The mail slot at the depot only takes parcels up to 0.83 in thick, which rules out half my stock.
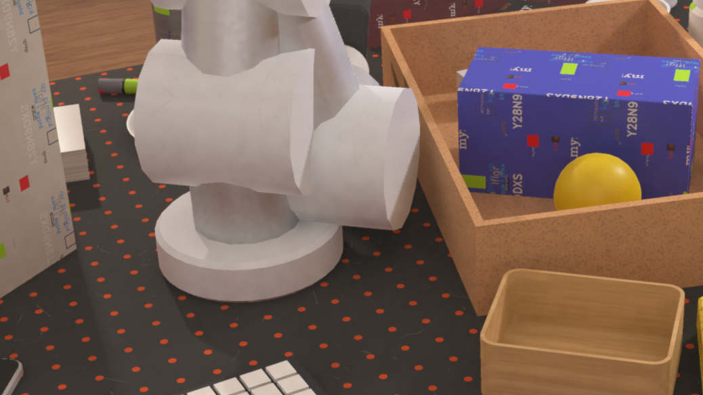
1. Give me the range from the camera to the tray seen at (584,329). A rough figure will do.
That's 42 in.
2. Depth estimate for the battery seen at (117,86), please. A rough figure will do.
Somewhere near 58 in.
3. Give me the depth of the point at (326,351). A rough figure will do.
Approximately 42 in.
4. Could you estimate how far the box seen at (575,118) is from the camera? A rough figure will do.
It's about 47 in away.
